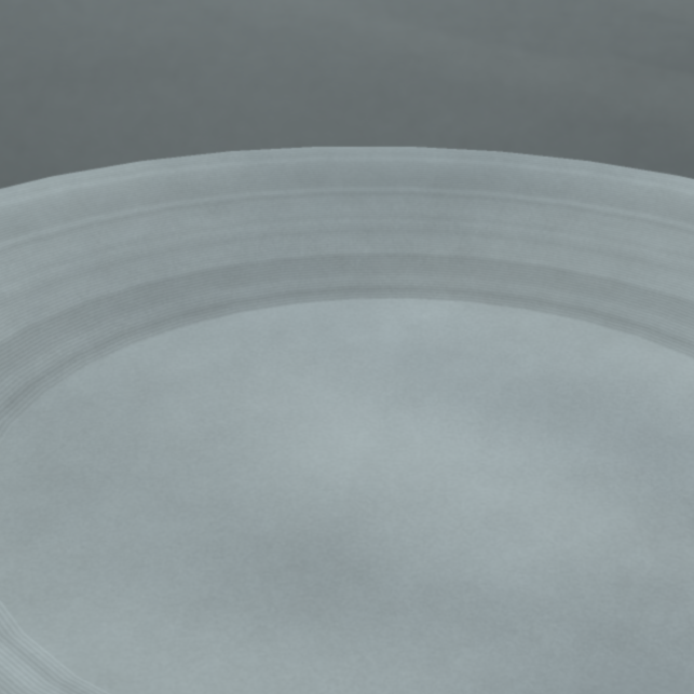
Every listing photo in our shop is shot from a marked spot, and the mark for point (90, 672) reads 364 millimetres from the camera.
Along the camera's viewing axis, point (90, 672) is 364 millimetres out.
